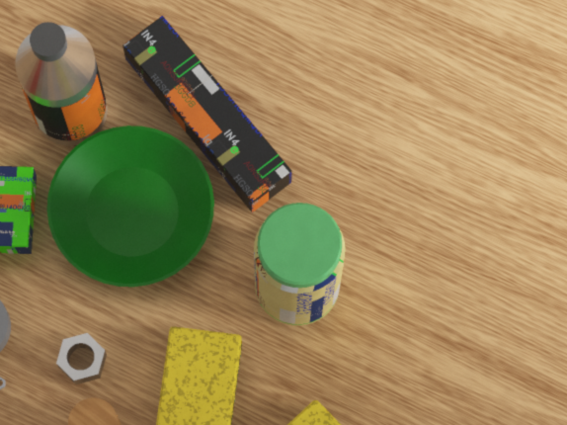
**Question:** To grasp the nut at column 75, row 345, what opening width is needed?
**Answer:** It measures about 0.04 m.

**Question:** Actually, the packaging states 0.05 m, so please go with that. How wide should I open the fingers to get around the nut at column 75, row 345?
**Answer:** 0.05 m, as you mentioned.

